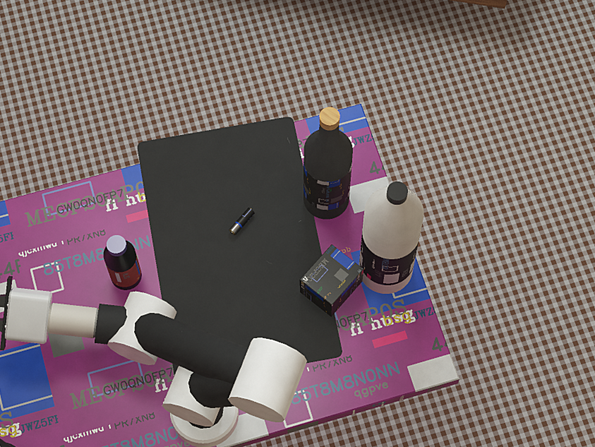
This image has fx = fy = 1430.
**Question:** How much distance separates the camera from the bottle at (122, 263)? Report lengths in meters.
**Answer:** 2.22 metres

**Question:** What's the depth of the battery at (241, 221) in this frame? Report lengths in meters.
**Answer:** 2.35 metres

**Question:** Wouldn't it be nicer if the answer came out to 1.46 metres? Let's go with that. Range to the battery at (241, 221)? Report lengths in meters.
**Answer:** 2.35 metres

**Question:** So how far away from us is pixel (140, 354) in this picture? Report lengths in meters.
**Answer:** 2.19 metres

